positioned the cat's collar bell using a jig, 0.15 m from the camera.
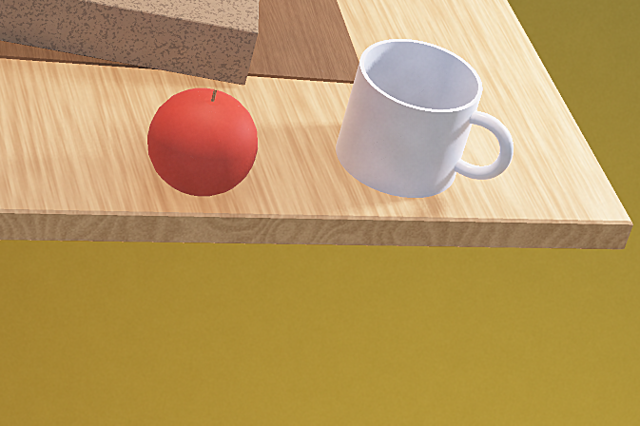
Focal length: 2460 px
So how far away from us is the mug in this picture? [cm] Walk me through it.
Real size ≈ 12.3 cm
Opposite edges: (348, 101), (512, 148)
Size in pixels = sqrt((512 - 348)^2 + (148 - 101)^2) = 171 px
Distance from the camera = focal length * real size / size in pixels = 2460 * 12.3 / 171 = 176.9 cm
